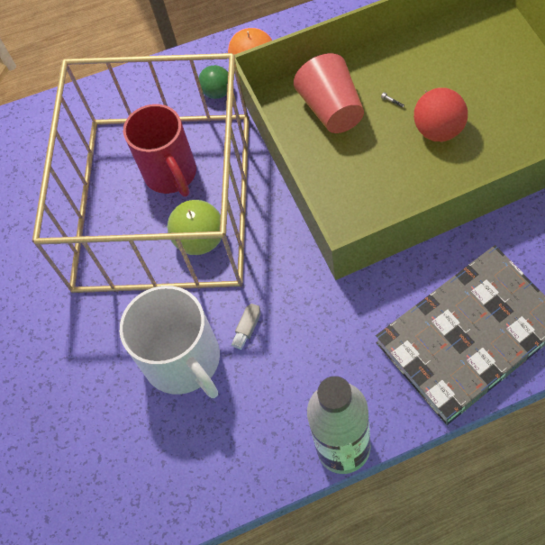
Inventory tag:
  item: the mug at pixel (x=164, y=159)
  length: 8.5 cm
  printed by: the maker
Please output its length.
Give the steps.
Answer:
Real span = 8.5 cm, as given
So the length is 8.5 cm.
